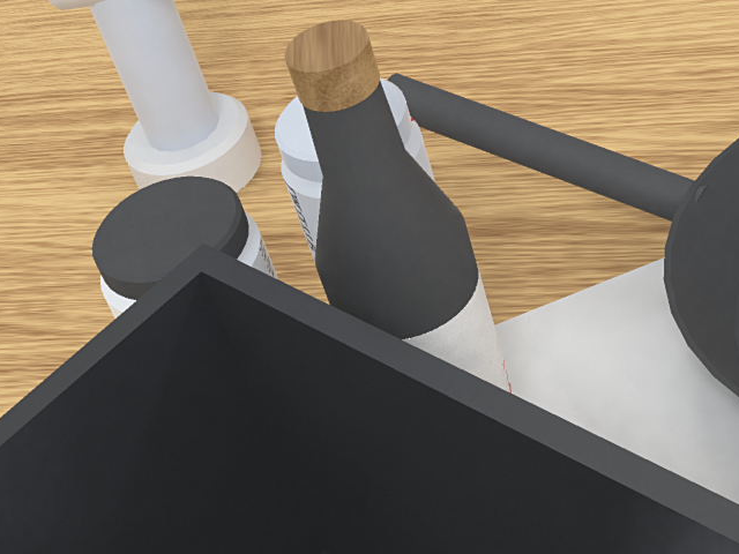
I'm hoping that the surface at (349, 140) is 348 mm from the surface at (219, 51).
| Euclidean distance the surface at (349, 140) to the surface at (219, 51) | 465 mm. |
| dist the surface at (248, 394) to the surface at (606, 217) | 259 mm. |
